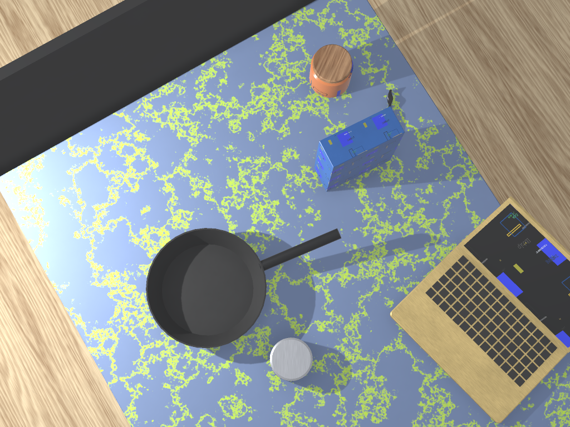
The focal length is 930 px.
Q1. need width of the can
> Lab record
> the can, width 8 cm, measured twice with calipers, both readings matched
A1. 8 cm.

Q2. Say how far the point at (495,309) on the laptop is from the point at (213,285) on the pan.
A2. 55 cm.

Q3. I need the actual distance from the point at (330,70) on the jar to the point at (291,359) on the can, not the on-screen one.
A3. 56 cm.

